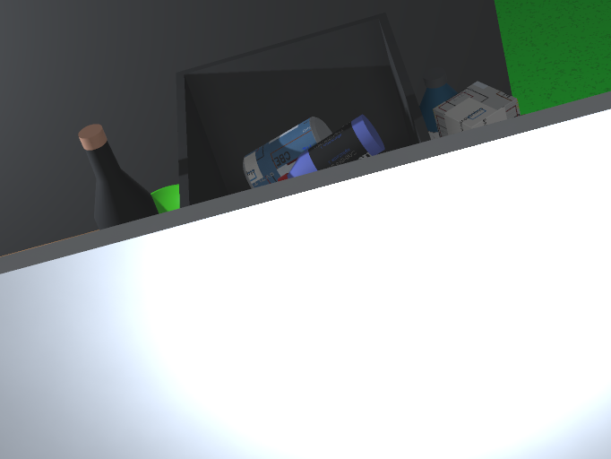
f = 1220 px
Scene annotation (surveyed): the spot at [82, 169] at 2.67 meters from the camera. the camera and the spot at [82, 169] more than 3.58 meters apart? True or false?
false
